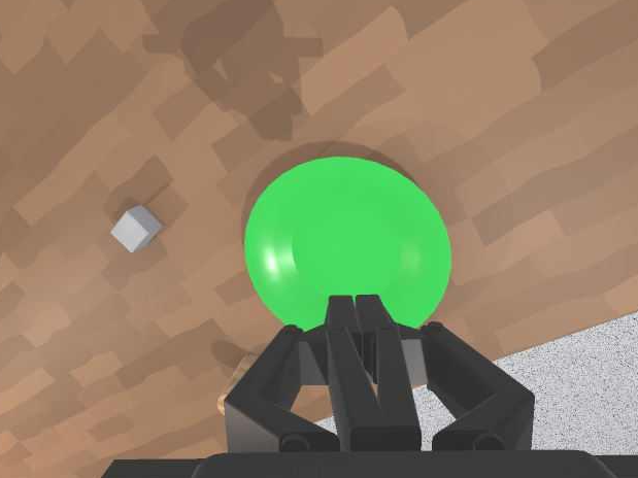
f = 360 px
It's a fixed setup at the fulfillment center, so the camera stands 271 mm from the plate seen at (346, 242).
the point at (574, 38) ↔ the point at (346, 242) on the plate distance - 179 mm.
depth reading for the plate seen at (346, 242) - 271 mm.
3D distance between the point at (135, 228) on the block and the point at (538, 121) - 292 mm.
